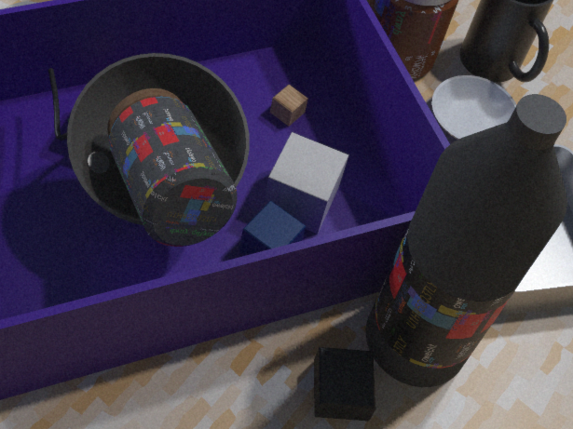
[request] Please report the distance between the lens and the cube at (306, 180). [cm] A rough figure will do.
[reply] 82 cm
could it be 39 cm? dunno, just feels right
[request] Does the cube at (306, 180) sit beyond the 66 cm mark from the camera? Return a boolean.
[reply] true
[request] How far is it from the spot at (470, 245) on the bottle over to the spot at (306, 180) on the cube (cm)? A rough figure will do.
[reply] 24 cm
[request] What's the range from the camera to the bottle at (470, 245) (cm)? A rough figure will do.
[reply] 60 cm
